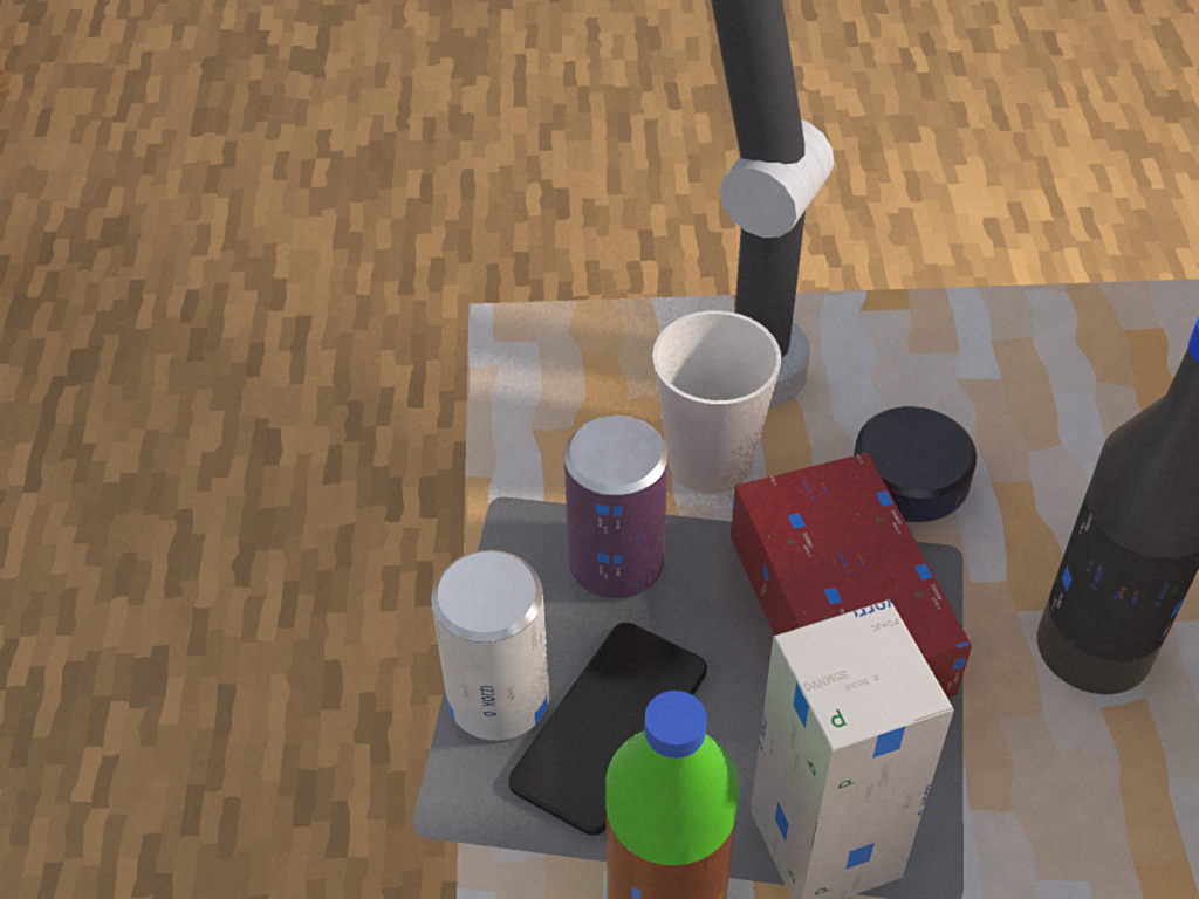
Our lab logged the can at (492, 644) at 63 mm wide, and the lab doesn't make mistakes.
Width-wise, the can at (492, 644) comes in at 63 mm.
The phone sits 1018 mm from the camera.
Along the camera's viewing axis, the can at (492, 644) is 930 mm out.
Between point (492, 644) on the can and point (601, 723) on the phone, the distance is 124 mm.
